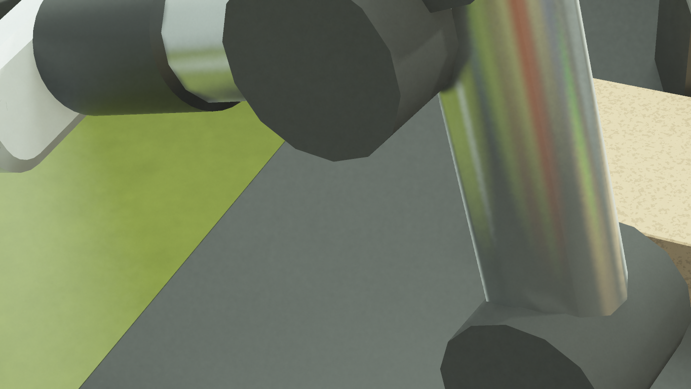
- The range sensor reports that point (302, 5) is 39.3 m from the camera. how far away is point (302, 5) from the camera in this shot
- 39.3 m can't be right. It looks like about 39.3 centimetres.
